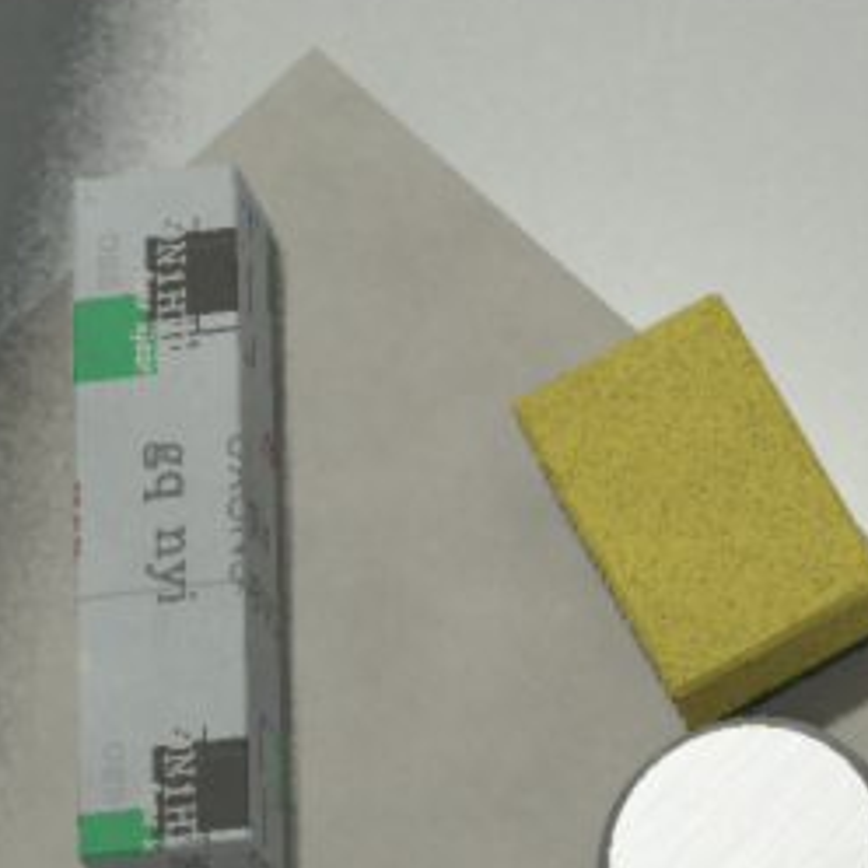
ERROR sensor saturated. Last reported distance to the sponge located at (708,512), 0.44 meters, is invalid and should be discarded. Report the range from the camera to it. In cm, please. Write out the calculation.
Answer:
Actual size ≈ 10.2 cm
Endpoints: (615, 347), (803, 679)
Size in pixels = √((803 − 615)² + (679 − 347)²) = 382 px
Focal length ≈ 4980 px
Depth = focal length × actual size ÷ size in pixels = 4980 × 10.2 ÷ 382 = 133.0 cm
